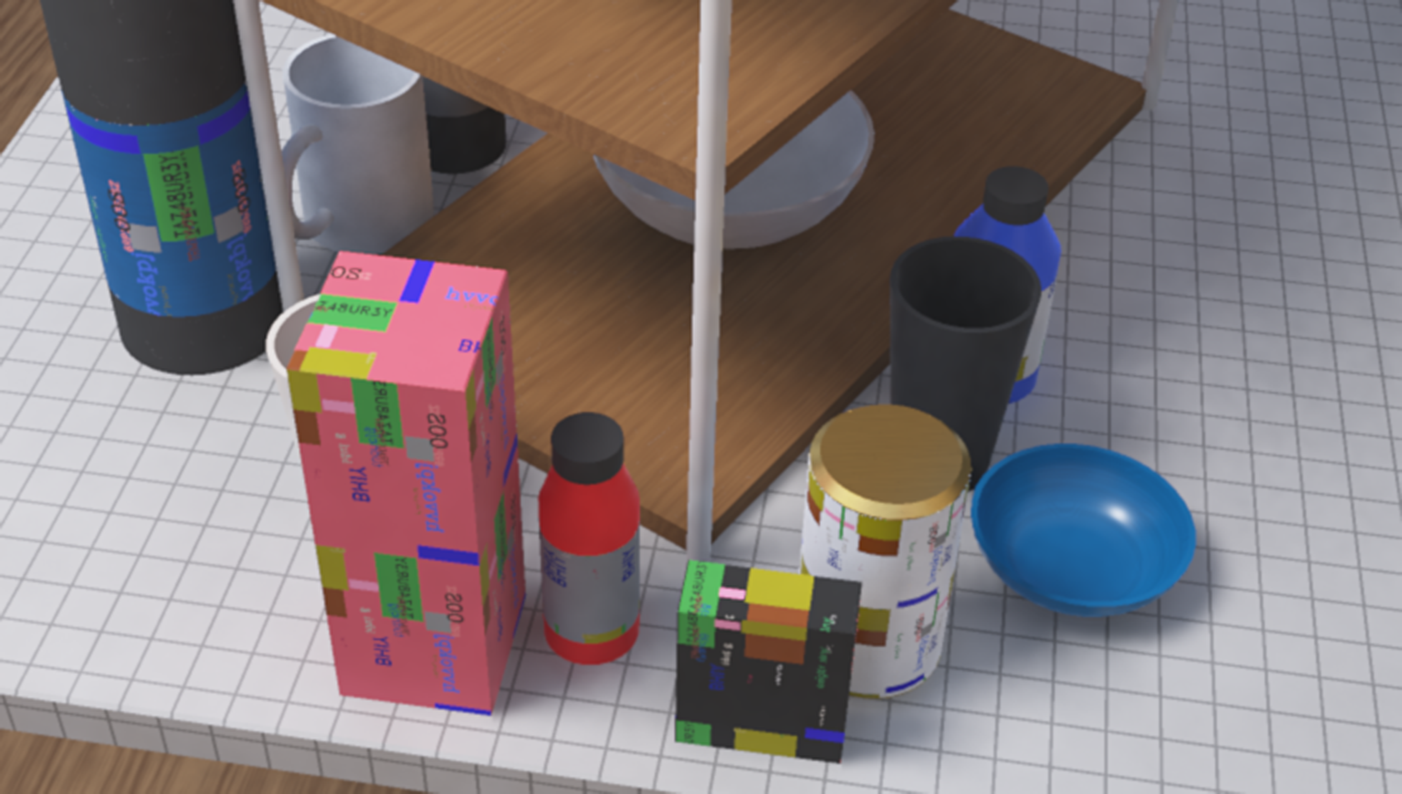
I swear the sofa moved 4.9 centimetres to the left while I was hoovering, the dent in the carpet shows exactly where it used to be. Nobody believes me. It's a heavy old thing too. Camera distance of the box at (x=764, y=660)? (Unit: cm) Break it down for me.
Physical size ~ 7.1 cm
Edge pixels: (676, 651), (850, 672)
Apparent size = sqrt((850 - 676)**2 + (672 - 651)**2) = 175 px
Focal length ~ 1960 px
Depth = focal length * physical size / apparent size = 1960 * 7.1 / 175 = 79.5 cm
